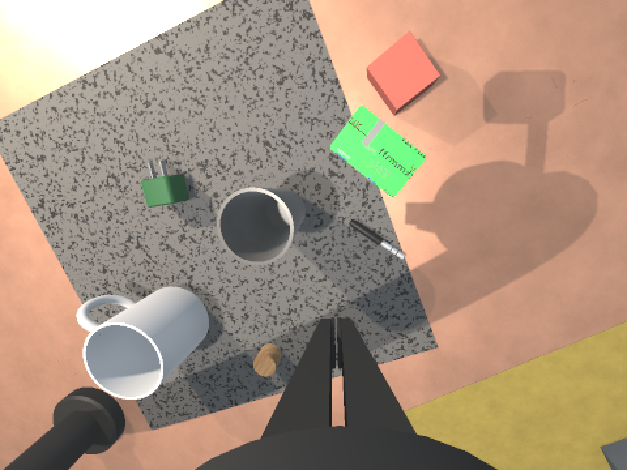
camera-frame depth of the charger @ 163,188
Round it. Estimated at 37 cm.
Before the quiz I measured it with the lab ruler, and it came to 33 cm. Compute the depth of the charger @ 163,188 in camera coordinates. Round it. It's 33 cm.
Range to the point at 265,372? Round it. That's 36 cm.
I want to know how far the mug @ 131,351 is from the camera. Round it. The camera is 37 cm from the mug @ 131,351.
